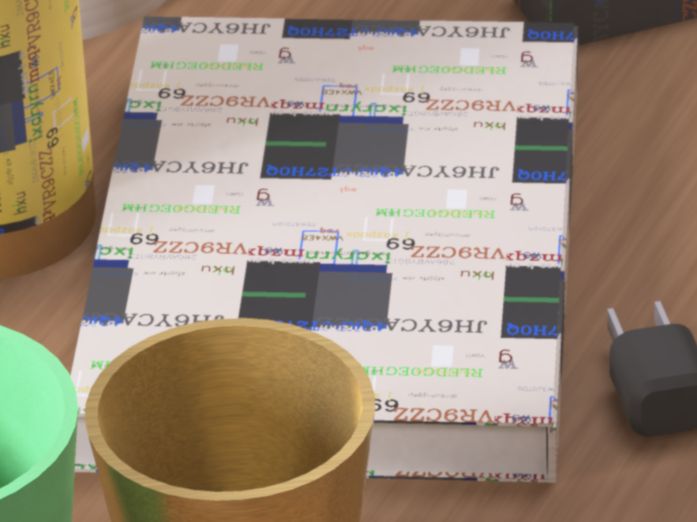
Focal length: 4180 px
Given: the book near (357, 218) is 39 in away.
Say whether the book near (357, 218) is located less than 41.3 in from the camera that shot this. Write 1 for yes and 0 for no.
1
